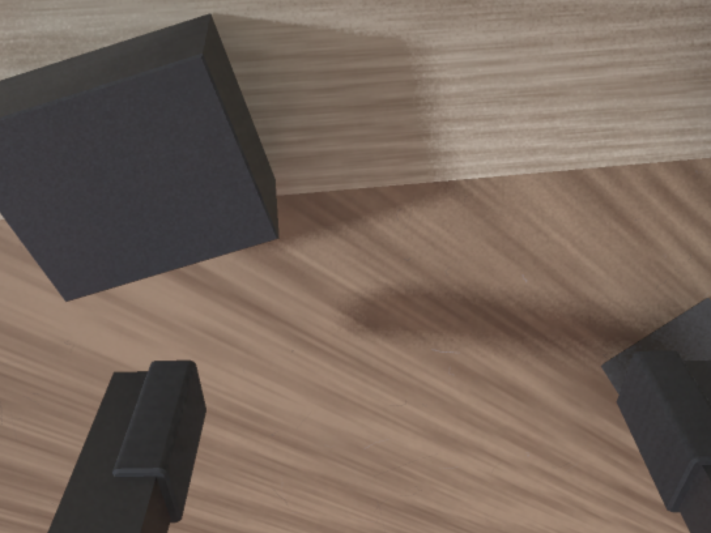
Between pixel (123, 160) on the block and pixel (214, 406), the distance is 9 centimetres.
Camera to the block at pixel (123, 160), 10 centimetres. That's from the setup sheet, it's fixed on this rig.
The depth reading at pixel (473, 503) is 22 centimetres.
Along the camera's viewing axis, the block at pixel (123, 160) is 10 centimetres out.
